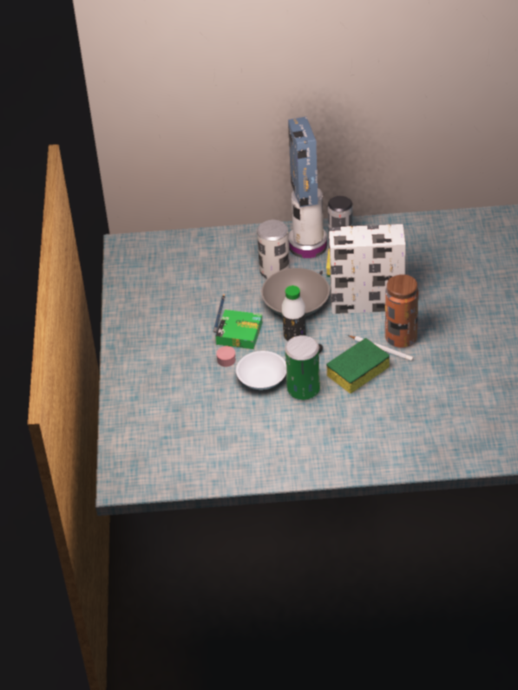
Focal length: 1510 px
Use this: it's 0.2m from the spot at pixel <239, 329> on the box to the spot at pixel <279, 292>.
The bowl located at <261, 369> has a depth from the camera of 3.98m.
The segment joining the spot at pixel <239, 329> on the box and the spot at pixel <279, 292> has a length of 0.2m.
